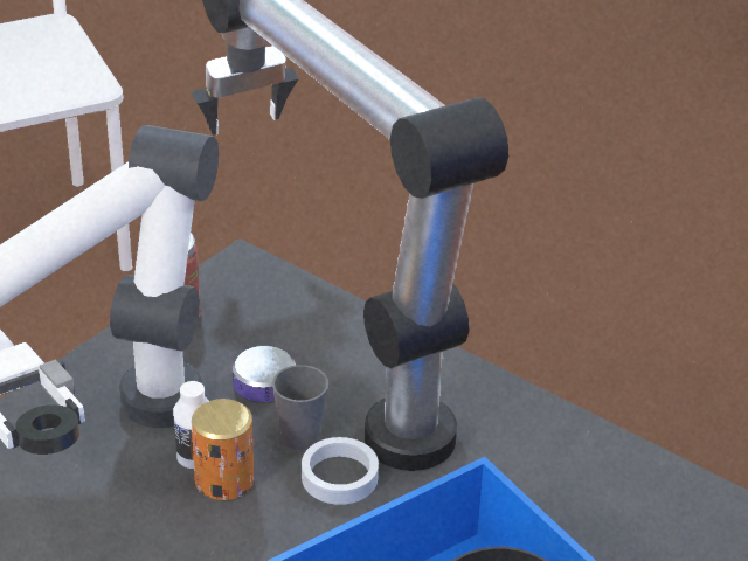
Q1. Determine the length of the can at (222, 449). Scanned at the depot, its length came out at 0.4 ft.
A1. 0.4 ft

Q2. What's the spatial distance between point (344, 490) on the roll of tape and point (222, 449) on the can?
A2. 0.5 ft

